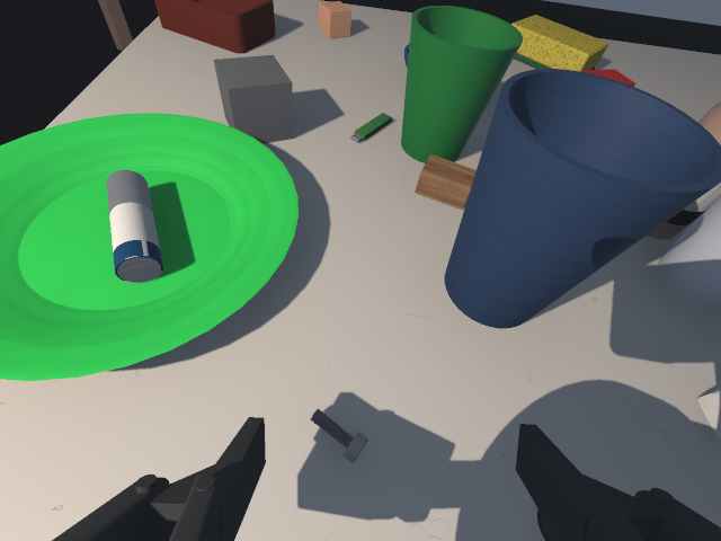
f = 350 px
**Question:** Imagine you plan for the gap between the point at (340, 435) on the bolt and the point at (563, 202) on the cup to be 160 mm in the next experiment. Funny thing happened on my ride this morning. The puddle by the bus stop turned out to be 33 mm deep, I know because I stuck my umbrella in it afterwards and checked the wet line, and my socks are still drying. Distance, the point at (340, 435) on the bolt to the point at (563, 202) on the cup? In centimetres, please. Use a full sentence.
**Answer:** Measured in 3D, the distance from the point at (340, 435) on the bolt to the point at (563, 202) on the cup is 12.4 centimetres.

